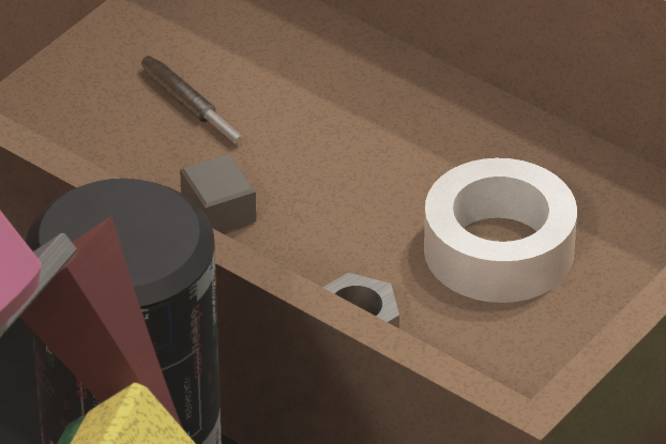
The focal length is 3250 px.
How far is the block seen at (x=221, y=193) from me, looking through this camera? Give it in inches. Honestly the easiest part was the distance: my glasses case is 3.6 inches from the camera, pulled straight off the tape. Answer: 43 inches.
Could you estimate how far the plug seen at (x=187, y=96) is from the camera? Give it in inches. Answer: 45 inches.
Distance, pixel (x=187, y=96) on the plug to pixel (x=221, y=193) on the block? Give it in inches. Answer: 2.4 inches.
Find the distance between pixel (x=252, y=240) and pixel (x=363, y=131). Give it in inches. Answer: 2.7 inches.
